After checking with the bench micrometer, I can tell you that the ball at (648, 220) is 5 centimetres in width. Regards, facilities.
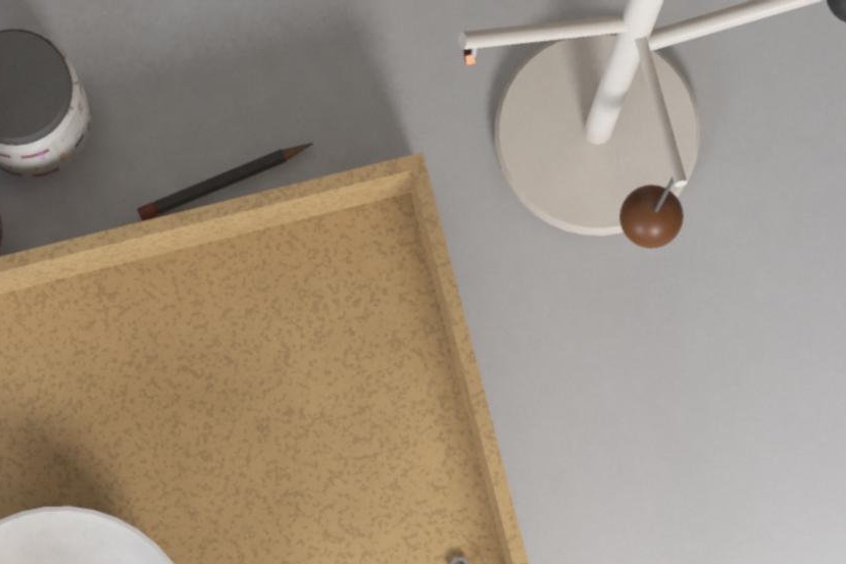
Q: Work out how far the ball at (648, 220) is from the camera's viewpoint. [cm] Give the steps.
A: Actual span ≈ 5.0 cm (given)
Endpoints: (628, 238), (673, 194)
Span in pixels = √((673 − 628)² + (238 − 194)²) = 63 px
Focal length ≈ 2650 px
Depth = focal length × actual span / span in pixels = 2650 × 5.0 / 63 = 210.3 cm
